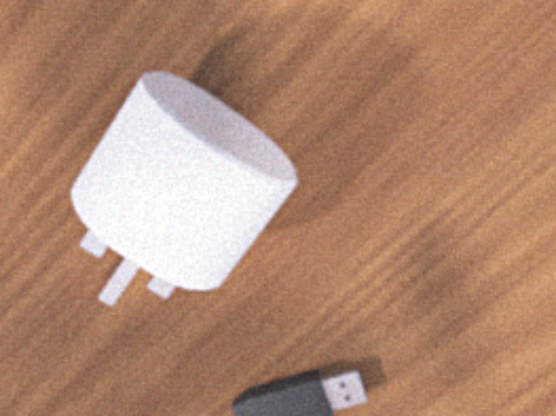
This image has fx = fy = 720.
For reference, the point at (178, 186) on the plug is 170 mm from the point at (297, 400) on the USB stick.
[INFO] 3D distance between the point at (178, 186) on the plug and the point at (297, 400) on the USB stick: 170 mm
